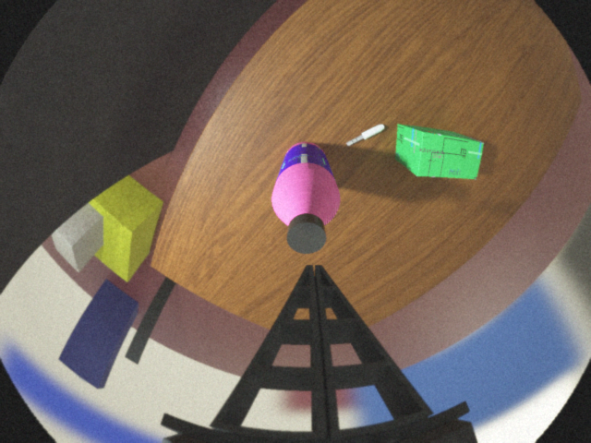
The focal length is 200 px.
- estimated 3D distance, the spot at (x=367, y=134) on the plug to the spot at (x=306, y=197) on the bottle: 0.19 metres
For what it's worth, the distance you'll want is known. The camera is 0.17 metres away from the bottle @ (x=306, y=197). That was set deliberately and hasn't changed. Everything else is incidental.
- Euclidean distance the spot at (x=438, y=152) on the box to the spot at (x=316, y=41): 0.24 metres
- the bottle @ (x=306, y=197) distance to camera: 0.17 metres
